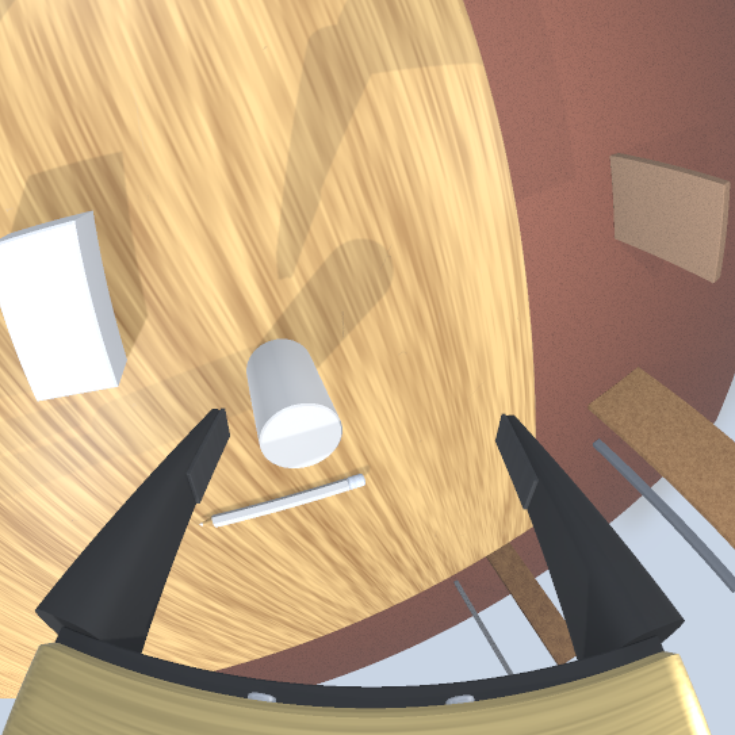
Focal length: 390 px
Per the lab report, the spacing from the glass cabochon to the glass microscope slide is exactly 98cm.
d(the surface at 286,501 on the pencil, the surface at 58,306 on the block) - 18cm
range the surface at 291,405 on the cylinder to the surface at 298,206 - 9cm
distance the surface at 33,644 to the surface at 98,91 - 56cm
